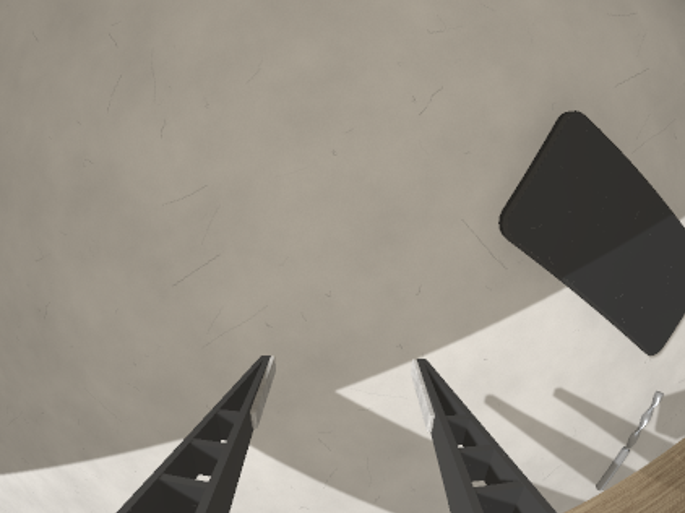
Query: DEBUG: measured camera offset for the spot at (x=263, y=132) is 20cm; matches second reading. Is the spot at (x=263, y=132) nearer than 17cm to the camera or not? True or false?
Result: false
